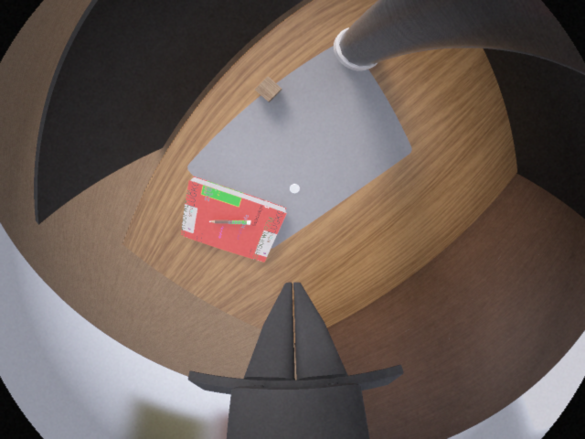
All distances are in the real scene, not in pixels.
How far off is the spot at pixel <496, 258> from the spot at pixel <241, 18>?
Around 1.16 meters, point to point.
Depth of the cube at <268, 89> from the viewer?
I'd say 0.297 meters.
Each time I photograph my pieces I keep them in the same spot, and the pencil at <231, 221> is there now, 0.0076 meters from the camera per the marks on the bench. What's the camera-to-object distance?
I think there's been a mix-up: it looks like 0.423 meters, not 0.0076 meters.
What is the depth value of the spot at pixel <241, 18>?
Maybe 0.481 meters.
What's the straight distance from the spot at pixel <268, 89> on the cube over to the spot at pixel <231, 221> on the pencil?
It comes to 0.271 meters.
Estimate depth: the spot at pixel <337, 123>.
Depth: 0.362 meters.
